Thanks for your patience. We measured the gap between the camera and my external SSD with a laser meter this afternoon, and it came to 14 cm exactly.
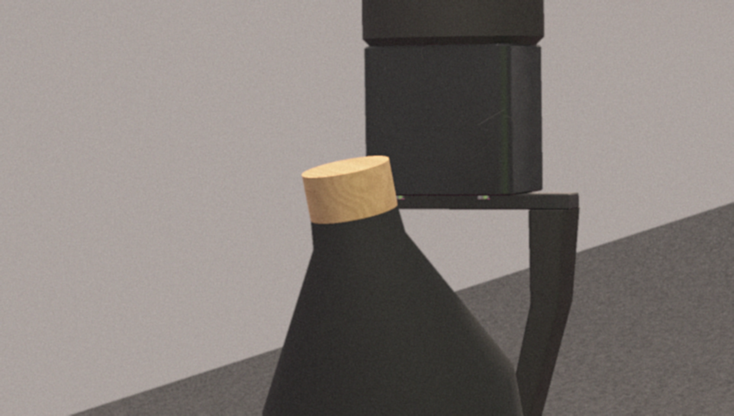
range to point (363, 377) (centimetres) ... 85.7
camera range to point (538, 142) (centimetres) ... 101.4
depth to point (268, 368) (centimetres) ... 560
